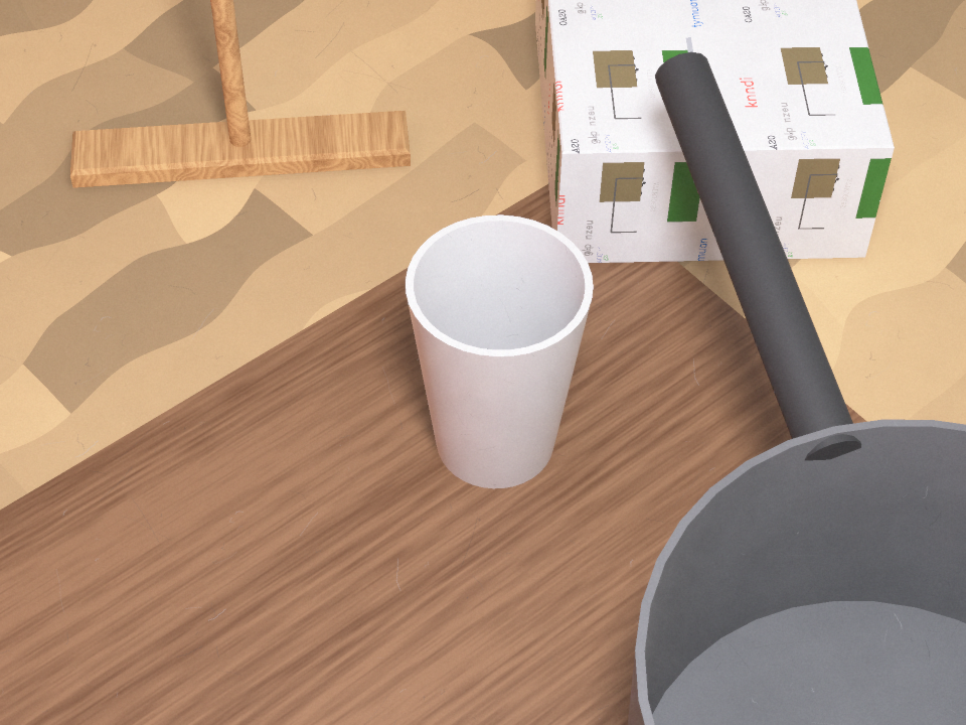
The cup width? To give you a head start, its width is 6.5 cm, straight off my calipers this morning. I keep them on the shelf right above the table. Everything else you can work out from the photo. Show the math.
Physical size ≈ 6.5 cm (as stated)
So the width is 6.5 cm.
